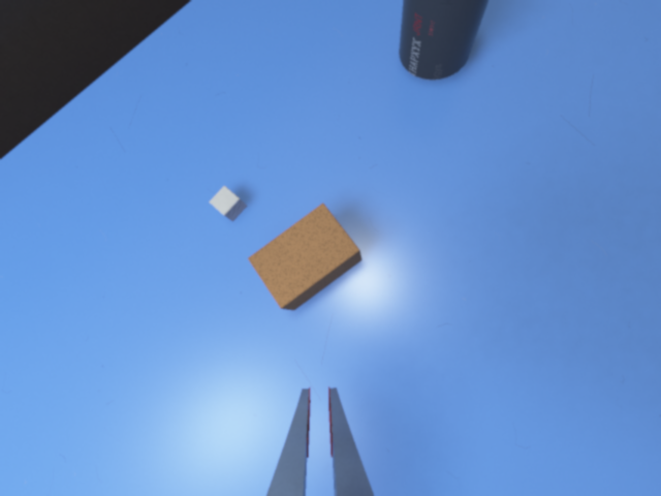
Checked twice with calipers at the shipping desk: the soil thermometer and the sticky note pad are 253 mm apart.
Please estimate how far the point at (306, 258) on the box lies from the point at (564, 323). 228 mm
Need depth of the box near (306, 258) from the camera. 276 mm
